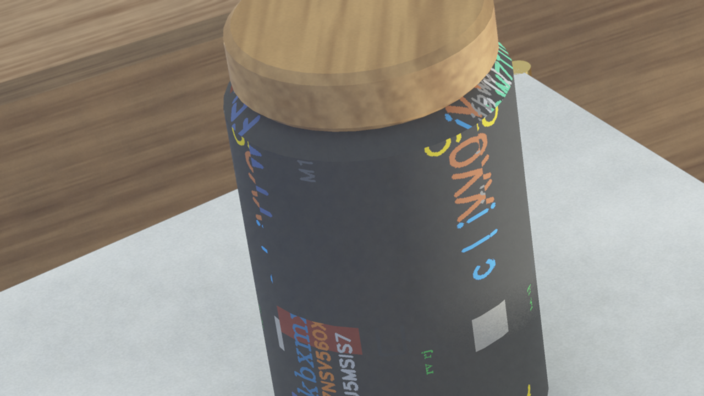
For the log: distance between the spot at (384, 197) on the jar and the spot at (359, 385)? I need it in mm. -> 53 mm
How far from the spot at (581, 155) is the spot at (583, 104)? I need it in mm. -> 516 mm
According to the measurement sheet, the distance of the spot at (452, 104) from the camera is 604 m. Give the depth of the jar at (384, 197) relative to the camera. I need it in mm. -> 603 mm
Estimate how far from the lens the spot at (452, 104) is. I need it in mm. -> That 604 m doesn't fit this picture. I'd estimate 604 mm.
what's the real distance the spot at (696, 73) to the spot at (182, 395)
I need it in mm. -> 651 mm
